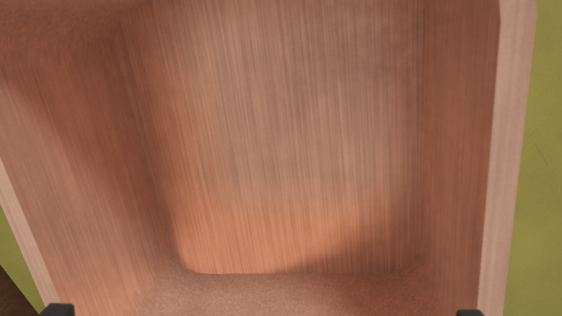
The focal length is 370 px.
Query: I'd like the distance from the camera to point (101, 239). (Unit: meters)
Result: It's 0.176 meters away.
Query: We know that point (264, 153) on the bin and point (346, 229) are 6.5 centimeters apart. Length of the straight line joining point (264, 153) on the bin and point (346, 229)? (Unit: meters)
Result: 0.065 meters
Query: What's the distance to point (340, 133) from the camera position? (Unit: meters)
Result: 0.194 meters from the camera.
